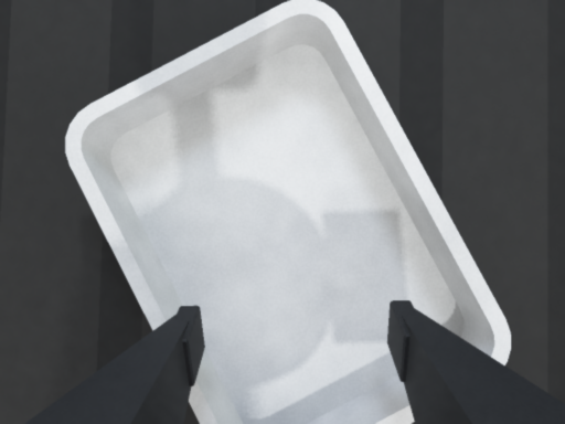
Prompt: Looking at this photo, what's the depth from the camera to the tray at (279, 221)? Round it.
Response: The tray at (279, 221) sits 16 centimeters from the camera.

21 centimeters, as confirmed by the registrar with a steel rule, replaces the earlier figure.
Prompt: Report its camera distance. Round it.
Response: Seen from the camera, the tray at (279, 221) lies at a depth of 21 centimeters.

